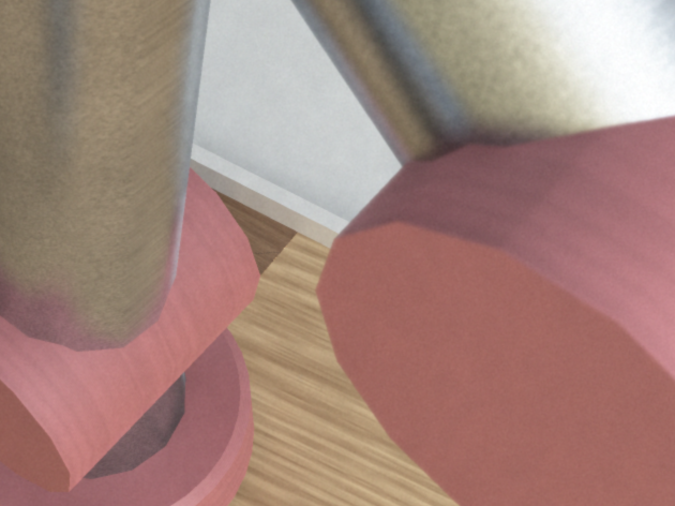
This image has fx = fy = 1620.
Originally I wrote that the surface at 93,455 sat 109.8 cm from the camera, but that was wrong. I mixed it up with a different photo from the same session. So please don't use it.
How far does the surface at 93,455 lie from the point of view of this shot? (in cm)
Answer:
55.5 cm
